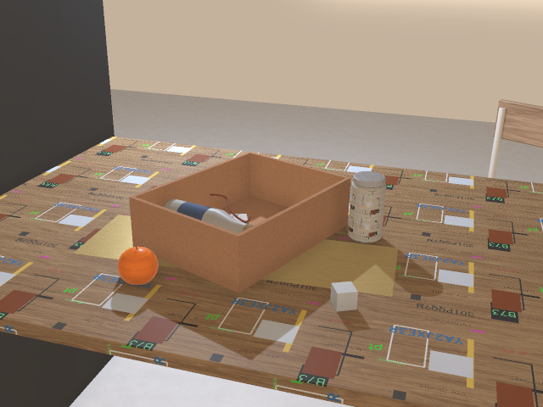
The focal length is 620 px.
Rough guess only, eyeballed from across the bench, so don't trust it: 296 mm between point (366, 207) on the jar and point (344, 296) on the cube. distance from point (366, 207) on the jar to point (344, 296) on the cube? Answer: 288 mm
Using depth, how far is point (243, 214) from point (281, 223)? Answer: 201 mm
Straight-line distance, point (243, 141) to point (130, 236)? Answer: 3496 mm
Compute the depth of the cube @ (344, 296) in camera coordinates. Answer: 1117 mm
